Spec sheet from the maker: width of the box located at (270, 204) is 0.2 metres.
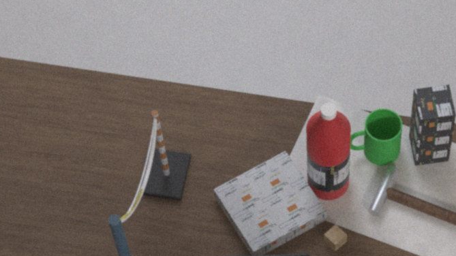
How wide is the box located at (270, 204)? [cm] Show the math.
True size = 20.0 cm (your figure)
So the width is 20.0 cm.
